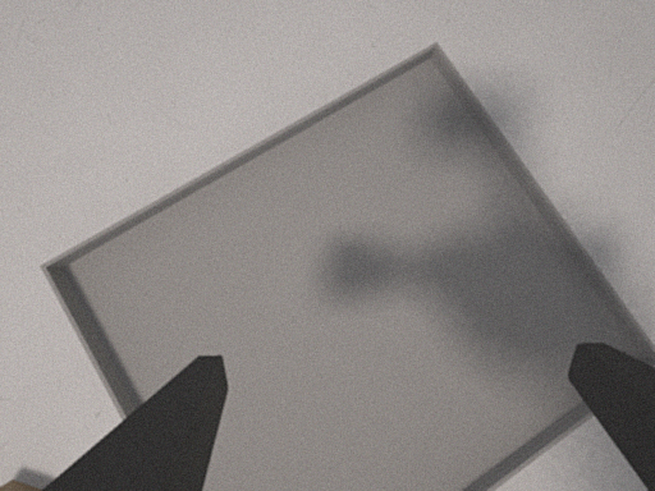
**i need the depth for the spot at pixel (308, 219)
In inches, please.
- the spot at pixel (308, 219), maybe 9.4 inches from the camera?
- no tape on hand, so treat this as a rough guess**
8.4 inches

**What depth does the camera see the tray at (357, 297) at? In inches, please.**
8.2 inches

